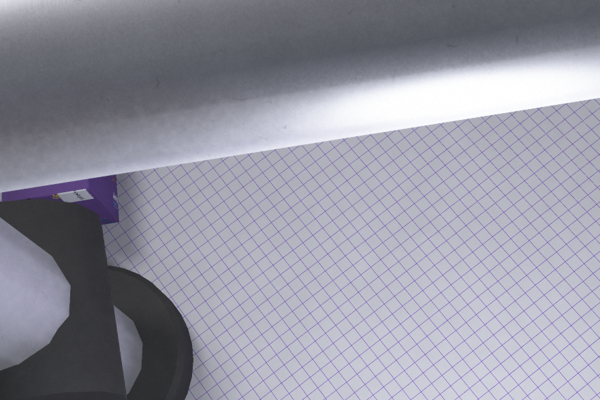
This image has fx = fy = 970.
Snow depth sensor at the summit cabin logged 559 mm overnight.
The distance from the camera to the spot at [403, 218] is 721 mm.
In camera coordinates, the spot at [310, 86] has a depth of 283 mm.
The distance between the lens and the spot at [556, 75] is 295 mm.
